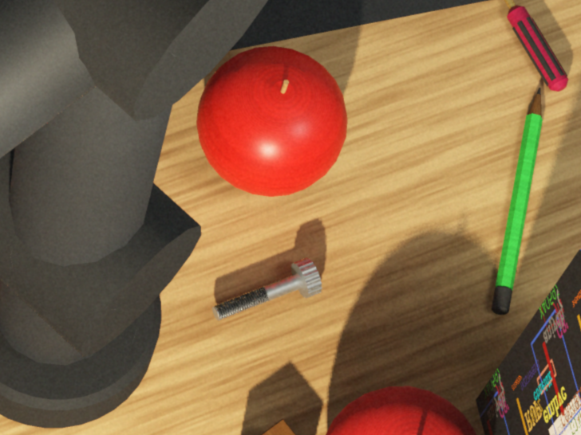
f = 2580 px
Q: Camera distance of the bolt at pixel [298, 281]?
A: Roughly 129.4 centimetres.
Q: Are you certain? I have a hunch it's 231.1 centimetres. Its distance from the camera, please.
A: Roughly 129.4 centimetres.
